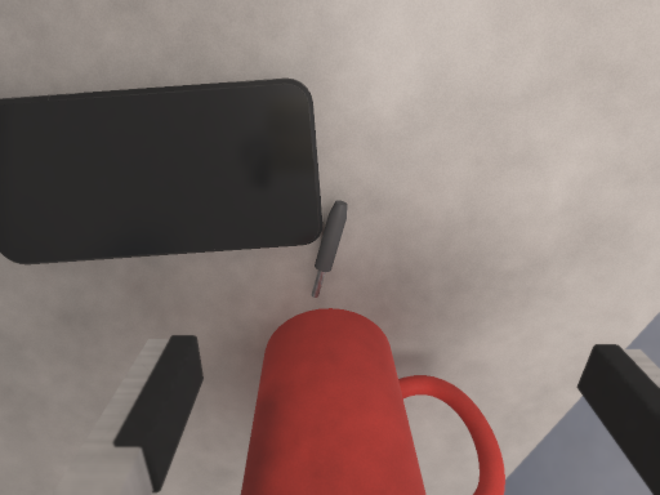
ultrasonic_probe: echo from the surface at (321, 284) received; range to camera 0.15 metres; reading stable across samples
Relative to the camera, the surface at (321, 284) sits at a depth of 0.15 metres.
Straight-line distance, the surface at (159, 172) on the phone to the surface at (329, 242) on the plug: 0.059 metres.
